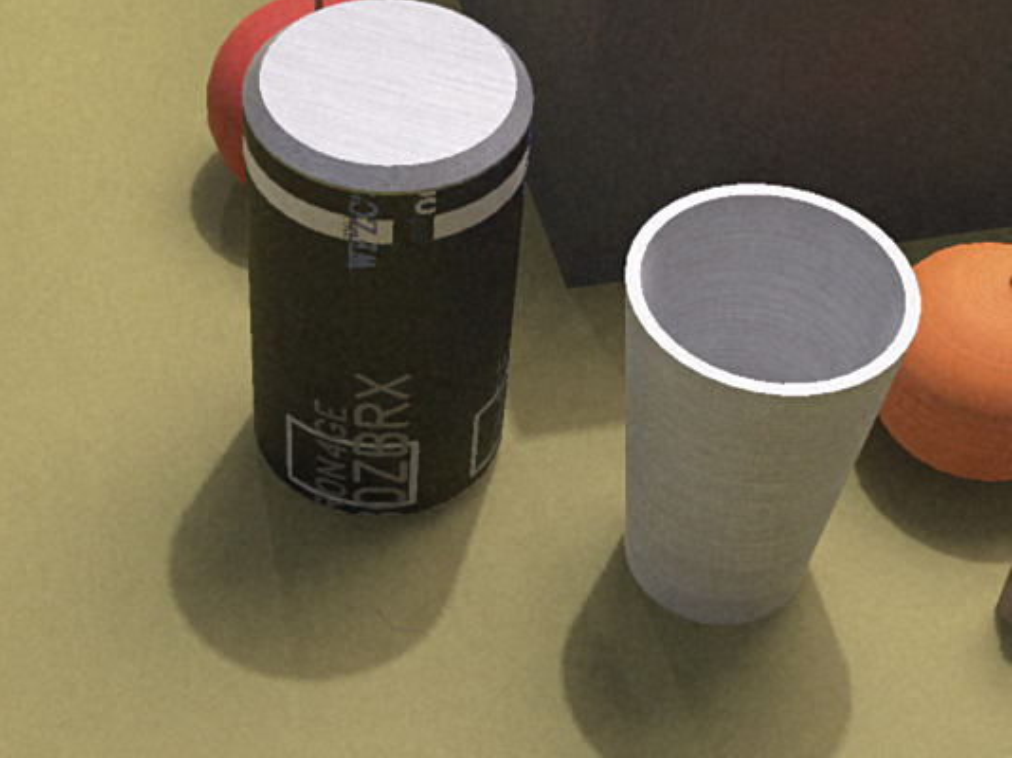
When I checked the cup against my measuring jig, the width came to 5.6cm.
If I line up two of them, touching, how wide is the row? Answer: 11.2cm
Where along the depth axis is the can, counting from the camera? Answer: 45.7cm
